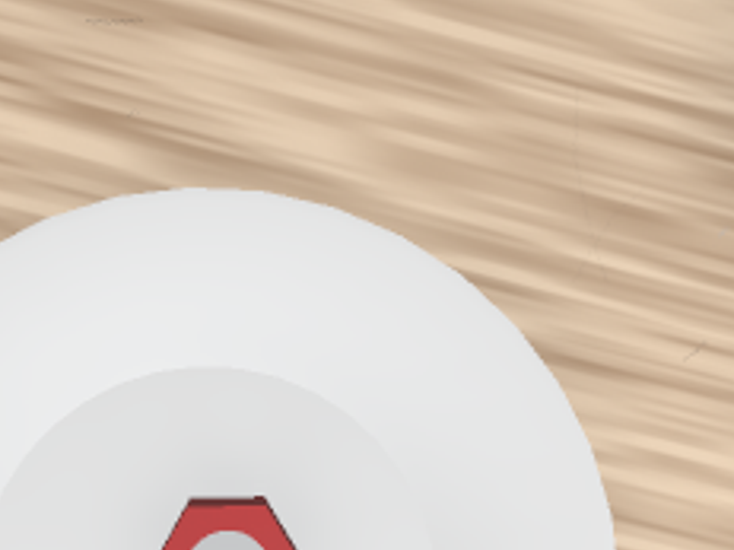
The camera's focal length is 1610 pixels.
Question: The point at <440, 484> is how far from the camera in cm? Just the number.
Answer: 39.4

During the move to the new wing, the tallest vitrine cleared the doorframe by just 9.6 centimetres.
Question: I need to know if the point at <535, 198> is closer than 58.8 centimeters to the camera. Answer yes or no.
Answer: Yes.

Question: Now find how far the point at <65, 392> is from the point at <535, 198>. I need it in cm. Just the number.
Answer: 12.5

